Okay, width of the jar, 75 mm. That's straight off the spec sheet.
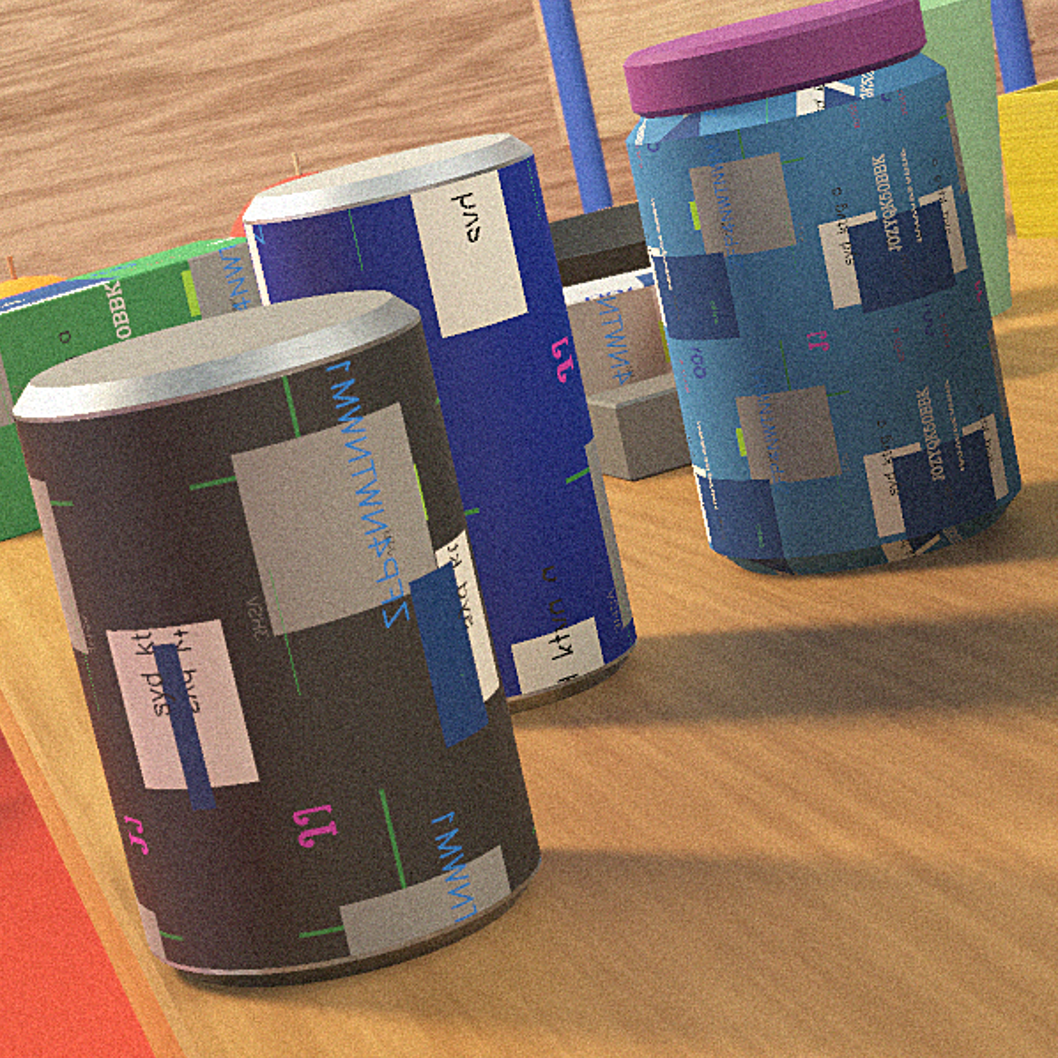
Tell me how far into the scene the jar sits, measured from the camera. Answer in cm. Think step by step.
Real size ≈ 7.5 cm, as given
Opposite edges: (664, 322), (980, 256)
Size in the image = √((980 - 664)² + (322 - 256)²) = 323 px
Focal length ≈ 2970 px
Depth = focal length × real size / size in the image = 2970 × 7.5 / 323 = 69.0 cm
